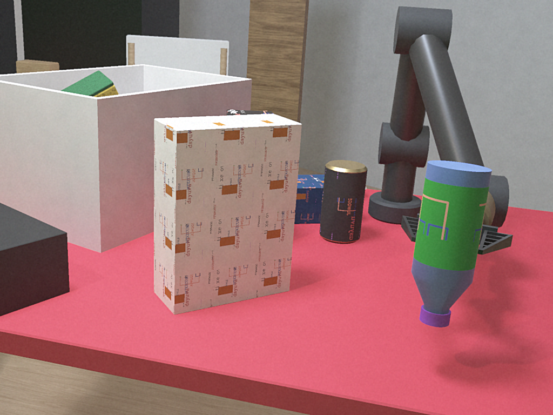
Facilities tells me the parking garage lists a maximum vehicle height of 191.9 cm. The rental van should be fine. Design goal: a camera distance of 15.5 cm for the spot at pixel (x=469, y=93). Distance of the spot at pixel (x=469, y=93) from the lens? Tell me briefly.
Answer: The depth of the spot at pixel (x=469, y=93) is 330 cm.
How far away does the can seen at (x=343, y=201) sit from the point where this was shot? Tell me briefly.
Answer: The z-distance from the camera to the can seen at (x=343, y=201) is 97.6 cm.
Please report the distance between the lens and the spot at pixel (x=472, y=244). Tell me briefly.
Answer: The spot at pixel (x=472, y=244) has a depth from the camera of 60.3 cm.
